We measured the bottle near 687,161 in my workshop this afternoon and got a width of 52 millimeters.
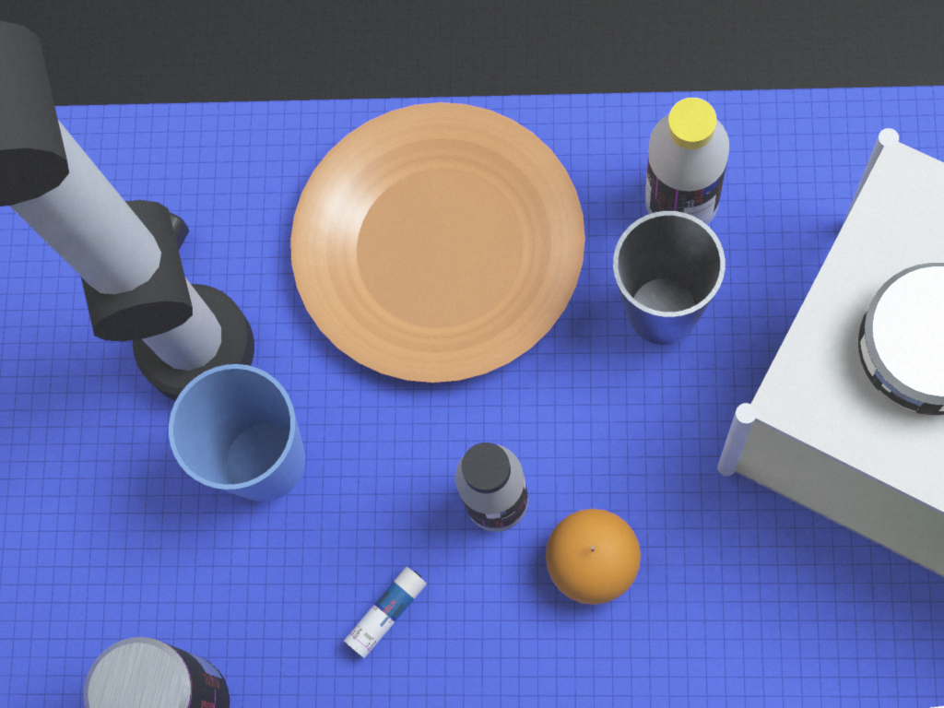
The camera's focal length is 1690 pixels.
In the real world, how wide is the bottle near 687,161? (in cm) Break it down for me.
True span: about 5.2 cm (given)
No estimate is needed, so the answer is 5.2 cm.
